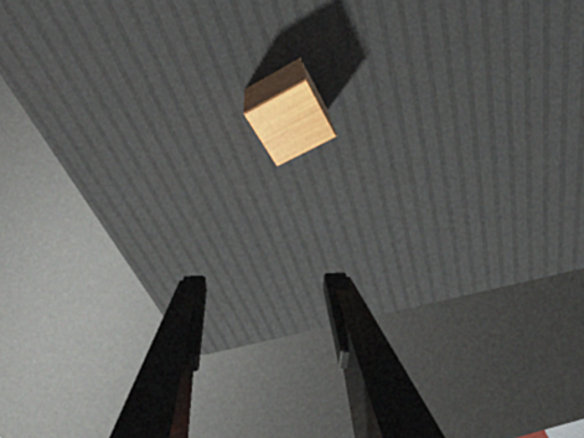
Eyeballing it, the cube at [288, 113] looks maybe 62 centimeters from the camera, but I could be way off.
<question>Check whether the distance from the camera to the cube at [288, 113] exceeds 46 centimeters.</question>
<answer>No.</answer>
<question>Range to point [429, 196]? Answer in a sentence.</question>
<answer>The distance between the lens and point [429, 196] is 27 centimeters.</answer>
